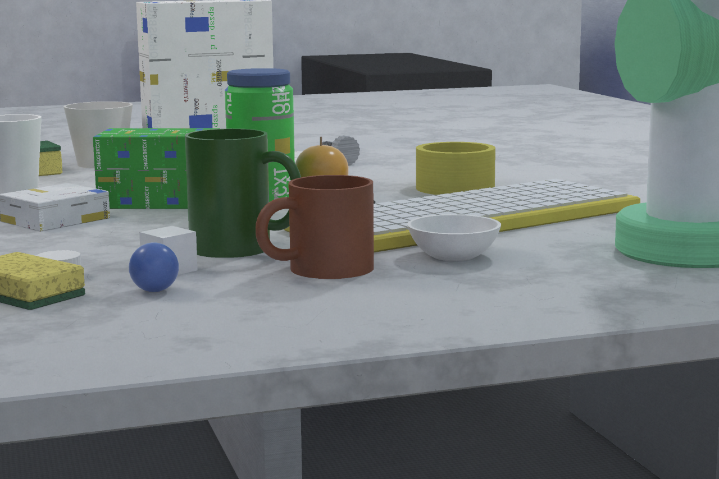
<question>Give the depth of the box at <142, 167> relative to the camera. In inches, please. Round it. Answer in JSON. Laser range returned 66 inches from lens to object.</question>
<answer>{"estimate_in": 66}</answer>
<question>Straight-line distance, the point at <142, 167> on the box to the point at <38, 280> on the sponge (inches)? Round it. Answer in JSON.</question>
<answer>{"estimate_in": 19}</answer>
